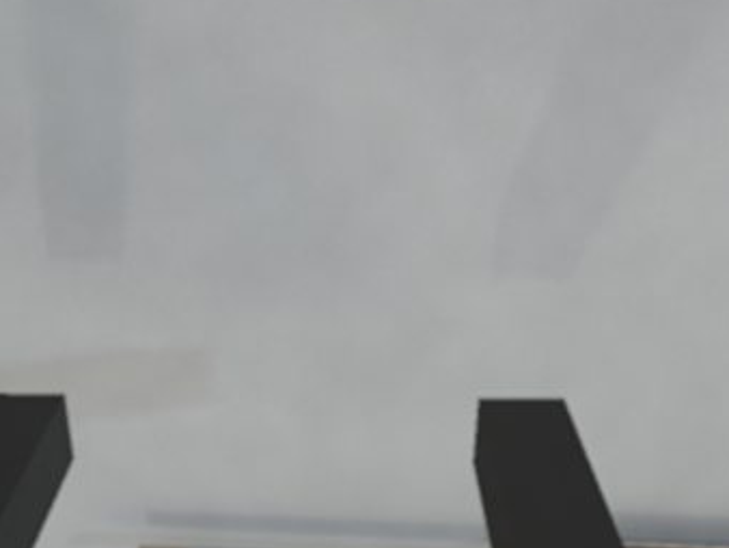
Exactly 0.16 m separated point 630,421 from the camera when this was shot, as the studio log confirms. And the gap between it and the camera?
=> 0.16 m
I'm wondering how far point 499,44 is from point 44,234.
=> approximately 0.08 m
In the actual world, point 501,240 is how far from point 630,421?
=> approximately 0.05 m
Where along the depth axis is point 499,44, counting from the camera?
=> approximately 0.13 m
